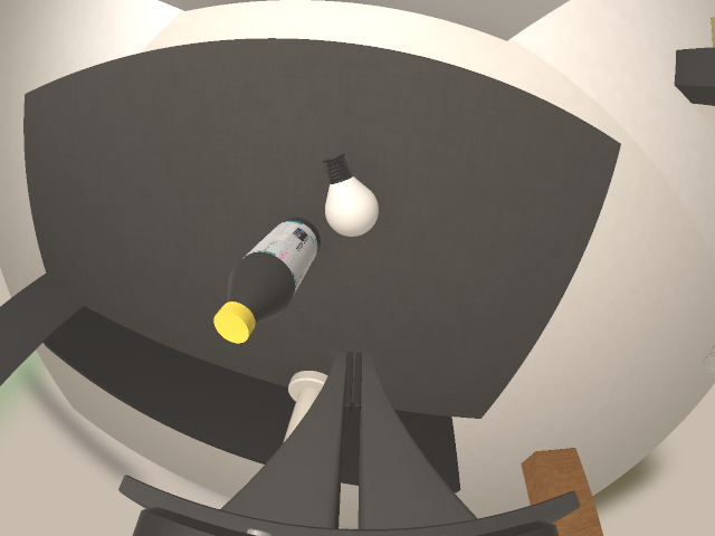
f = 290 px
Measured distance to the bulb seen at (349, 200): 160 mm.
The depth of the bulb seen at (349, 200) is 160 mm.
